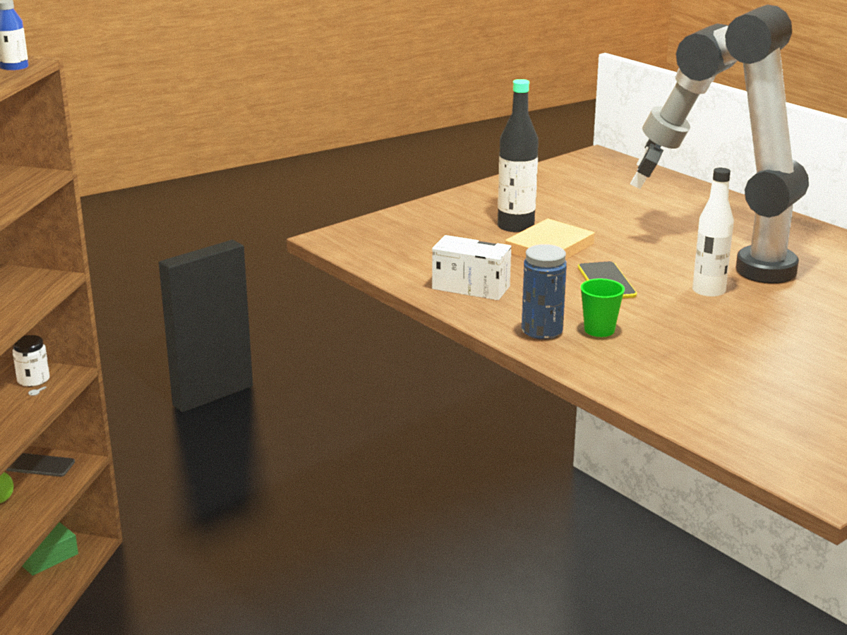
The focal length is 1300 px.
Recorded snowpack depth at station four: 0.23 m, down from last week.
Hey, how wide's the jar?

0.07 m

